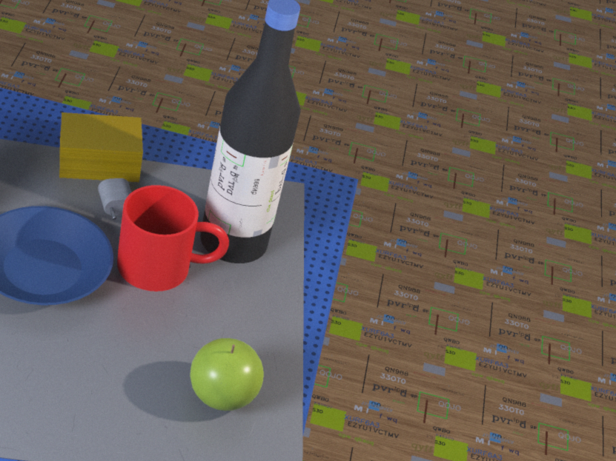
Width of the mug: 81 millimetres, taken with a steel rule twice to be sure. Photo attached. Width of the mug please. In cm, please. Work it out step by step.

Real span = 8.1 cm (as stated)
No estimate is needed, so the answer is 8.1 cm.
